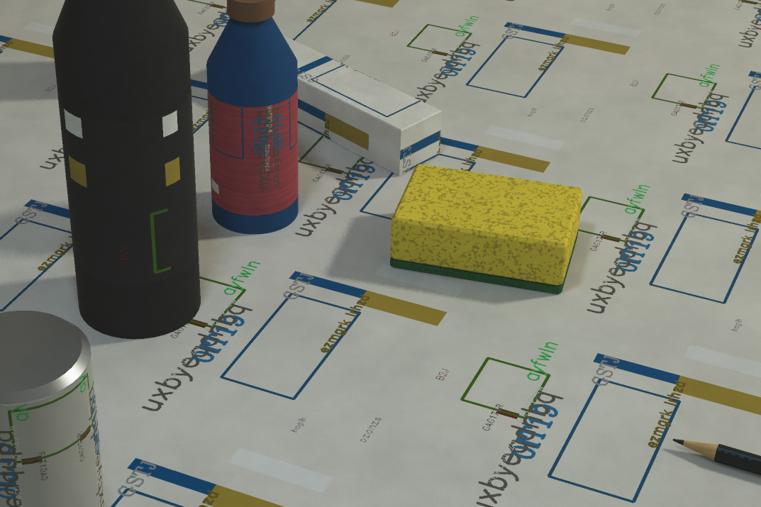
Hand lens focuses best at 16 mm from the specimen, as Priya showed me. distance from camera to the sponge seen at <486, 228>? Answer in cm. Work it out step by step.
Physical size ~ 11.5 cm
Edge pixels: (394, 212), (575, 242)
Size in pixels = sqrt((575 - 394)**2 + (242 - 212)**2) = 183 px
Focal length ~ 1620 px
Depth = focal length * physical size / size in pixels = 1620 * 11.5 / 183 = 101.8 cm
